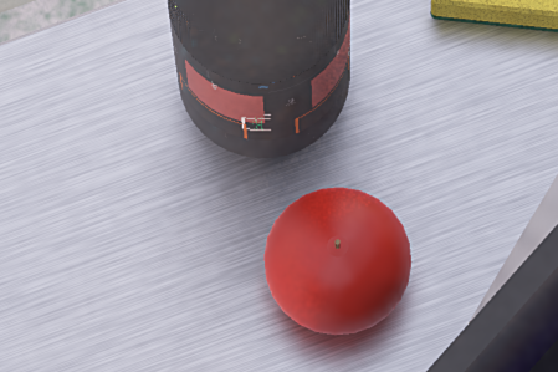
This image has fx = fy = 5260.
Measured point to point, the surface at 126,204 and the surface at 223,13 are 0.26 m apart.
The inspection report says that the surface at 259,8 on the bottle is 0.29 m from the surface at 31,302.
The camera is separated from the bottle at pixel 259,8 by 2.4 m.
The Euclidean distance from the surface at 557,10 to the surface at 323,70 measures 0.16 m.
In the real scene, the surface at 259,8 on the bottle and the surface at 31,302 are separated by 0.29 m, point to point.
